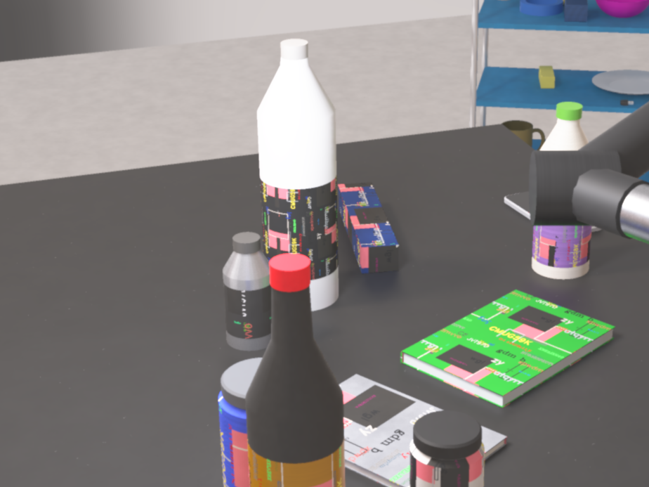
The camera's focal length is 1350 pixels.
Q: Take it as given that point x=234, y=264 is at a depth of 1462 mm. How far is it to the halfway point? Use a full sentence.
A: Going by the figure you gave, it's 731 mm.
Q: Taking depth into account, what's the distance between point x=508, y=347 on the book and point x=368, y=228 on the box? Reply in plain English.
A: Straight-line distance, point x=508, y=347 on the book to point x=368, y=228 on the box: 310 mm.
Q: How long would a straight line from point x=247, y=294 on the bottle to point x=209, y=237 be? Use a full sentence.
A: The vector from point x=247, y=294 on the bottle to point x=209, y=237 has a length of 326 mm.
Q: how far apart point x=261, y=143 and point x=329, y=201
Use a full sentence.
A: Between point x=261, y=143 and point x=329, y=201, the distance is 103 mm.
